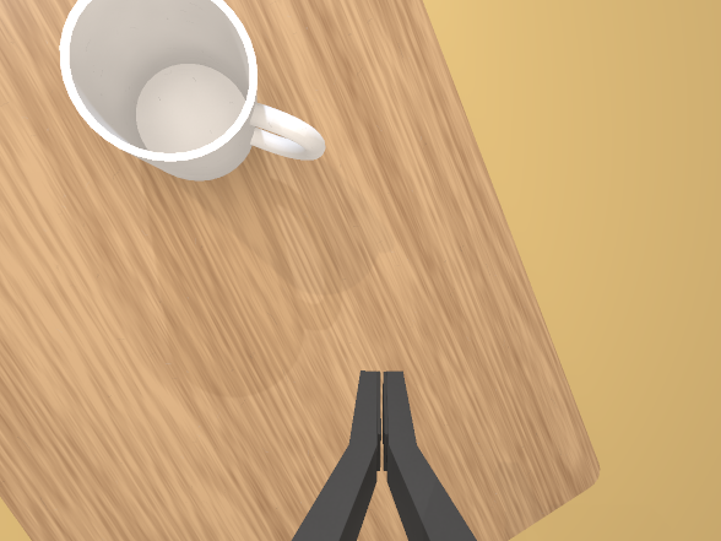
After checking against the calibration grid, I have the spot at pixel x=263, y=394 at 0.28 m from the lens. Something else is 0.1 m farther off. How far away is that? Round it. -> 0.38 m.
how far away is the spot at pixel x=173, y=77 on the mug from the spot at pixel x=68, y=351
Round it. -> About 0.16 m.
